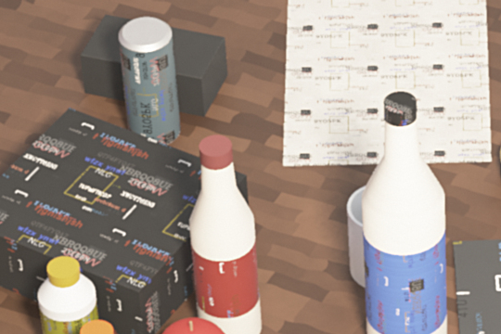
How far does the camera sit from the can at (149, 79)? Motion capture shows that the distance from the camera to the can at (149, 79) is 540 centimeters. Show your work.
Distance from the camera: about 540.0 cm (given)
Answer: 540.0 cm
